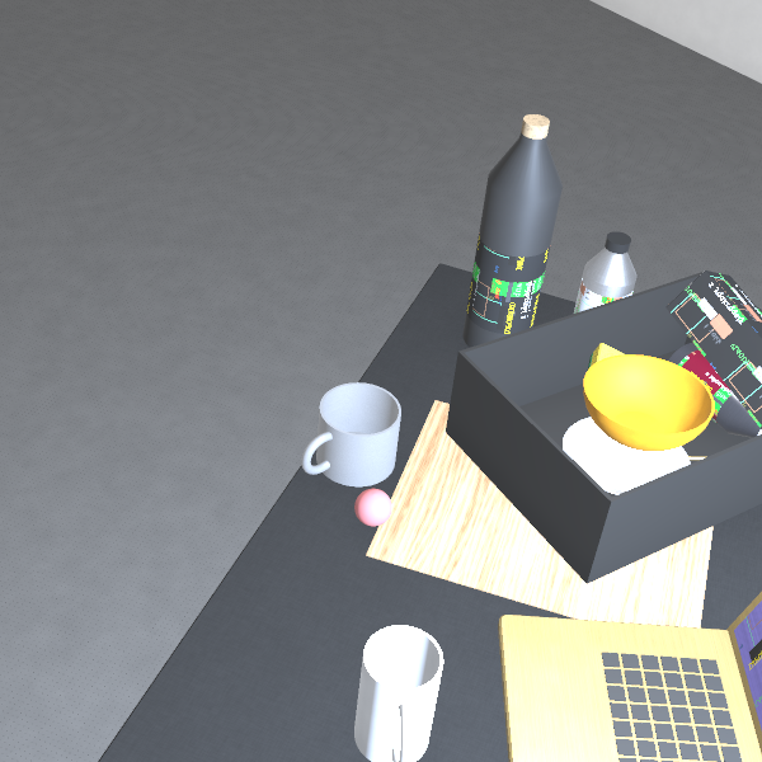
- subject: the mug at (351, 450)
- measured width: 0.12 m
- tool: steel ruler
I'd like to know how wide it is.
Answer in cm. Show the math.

True span ≈ 12.0 cm (as stated)
So the width is 12.0 cm.
